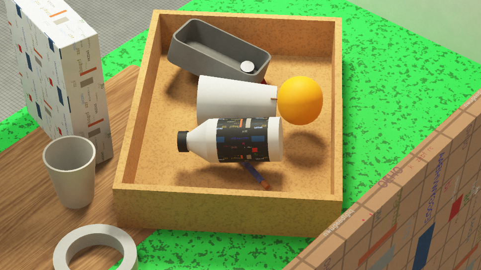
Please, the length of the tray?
0.15 m.

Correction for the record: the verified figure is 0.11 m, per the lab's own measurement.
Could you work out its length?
0.11 m.

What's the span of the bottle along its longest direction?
0.11 m.

